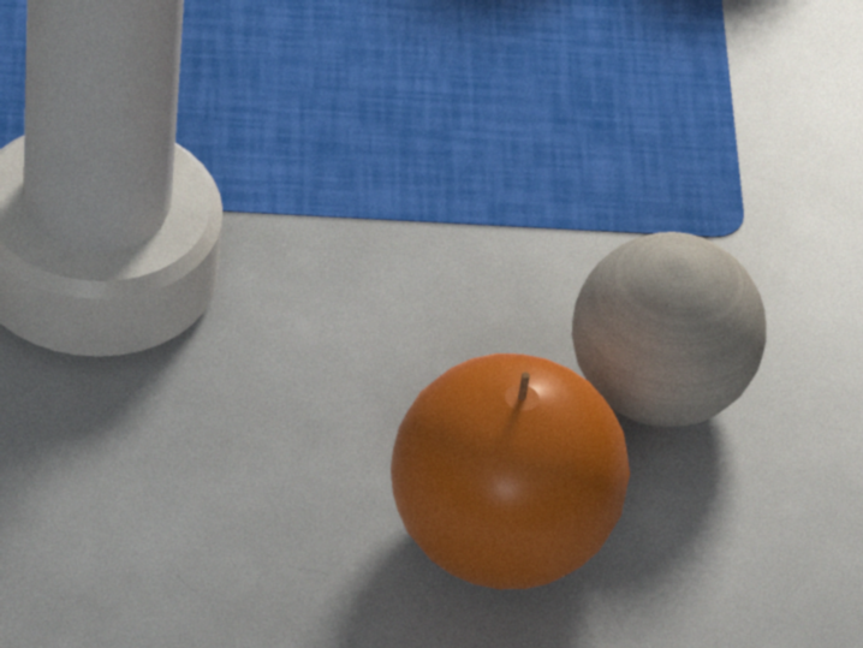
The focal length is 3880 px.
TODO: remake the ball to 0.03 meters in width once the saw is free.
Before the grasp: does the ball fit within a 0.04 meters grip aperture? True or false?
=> false
